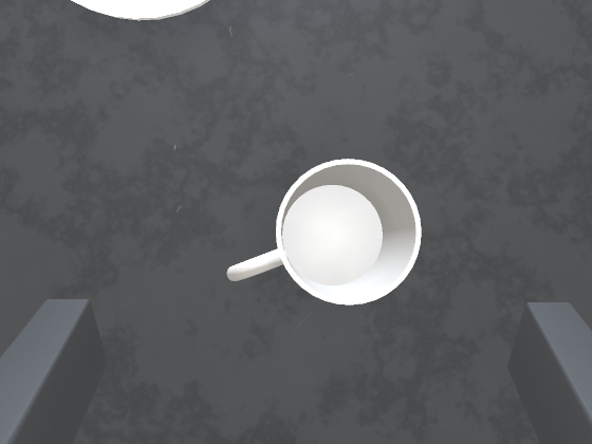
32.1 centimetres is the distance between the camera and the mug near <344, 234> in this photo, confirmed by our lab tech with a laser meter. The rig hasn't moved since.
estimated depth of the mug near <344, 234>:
32.1 centimetres.
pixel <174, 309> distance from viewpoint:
32 centimetres.
